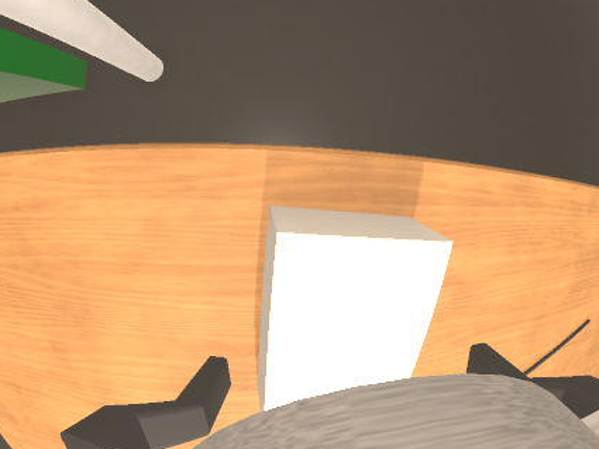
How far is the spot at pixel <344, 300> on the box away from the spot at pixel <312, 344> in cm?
2.5
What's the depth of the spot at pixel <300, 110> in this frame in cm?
102.7
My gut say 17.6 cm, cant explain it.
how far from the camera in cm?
102.7
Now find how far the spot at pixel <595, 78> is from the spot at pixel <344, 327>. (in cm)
238.2
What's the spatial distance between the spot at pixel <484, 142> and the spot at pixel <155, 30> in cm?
140.6
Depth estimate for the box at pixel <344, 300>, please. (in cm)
12.4
